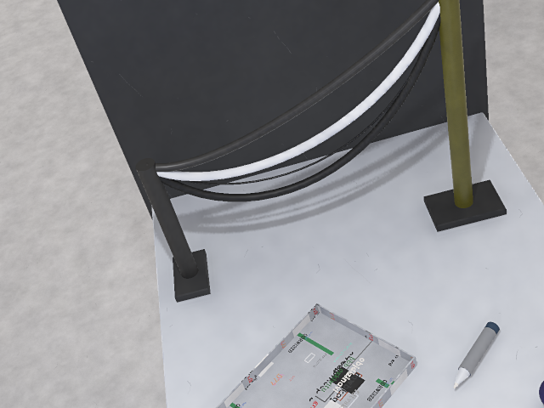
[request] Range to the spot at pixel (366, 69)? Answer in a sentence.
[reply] Relative to the camera, the spot at pixel (366, 69) sits at a depth of 1389 millimeters.
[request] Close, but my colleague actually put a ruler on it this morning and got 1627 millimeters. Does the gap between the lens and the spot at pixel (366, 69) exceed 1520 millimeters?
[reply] yes
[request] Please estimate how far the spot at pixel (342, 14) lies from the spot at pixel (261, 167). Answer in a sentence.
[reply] Measured in 3D, the distance from the spot at pixel (342, 14) to the spot at pixel (261, 167) is 364 millimeters.
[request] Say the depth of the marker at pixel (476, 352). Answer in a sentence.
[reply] Seen from the camera, the marker at pixel (476, 352) lies at a depth of 1271 millimeters.
